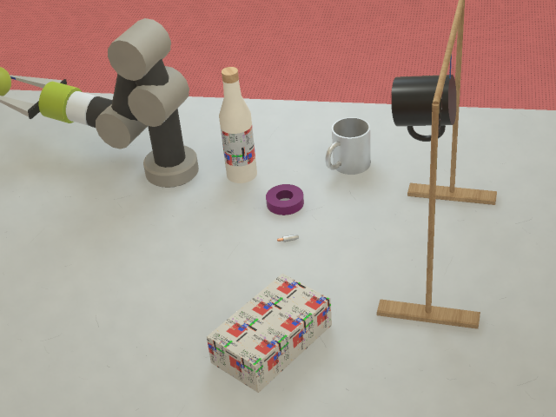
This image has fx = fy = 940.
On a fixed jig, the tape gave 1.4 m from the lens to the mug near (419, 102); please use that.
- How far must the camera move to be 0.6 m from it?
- 0.8 m.
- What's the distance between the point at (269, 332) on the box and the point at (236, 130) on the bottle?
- Around 0.46 m.
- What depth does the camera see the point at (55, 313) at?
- Around 1.53 m.
